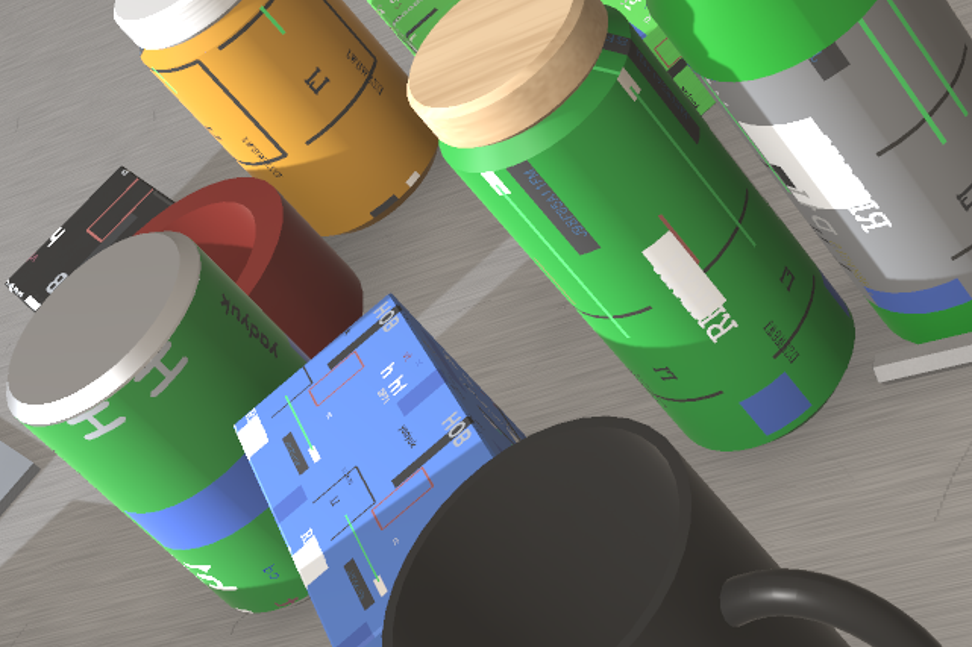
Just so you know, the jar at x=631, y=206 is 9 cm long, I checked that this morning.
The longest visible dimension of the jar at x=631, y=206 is 9 cm.
